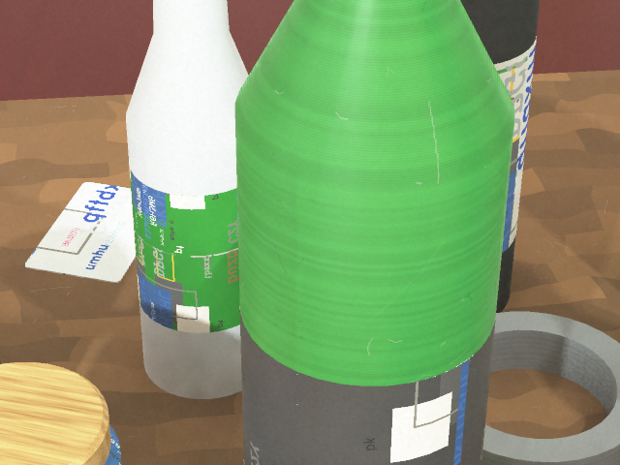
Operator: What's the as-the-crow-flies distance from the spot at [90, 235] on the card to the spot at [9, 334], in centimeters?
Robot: about 9 cm
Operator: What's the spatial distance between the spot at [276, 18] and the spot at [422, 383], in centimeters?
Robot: about 202.2 cm
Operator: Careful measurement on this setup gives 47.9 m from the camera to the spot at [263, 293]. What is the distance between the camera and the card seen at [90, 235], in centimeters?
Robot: about 81.6 cm
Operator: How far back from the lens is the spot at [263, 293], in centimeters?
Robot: I think there's been a mix-up: it looks like 47.9 cm, not 47.9 m.
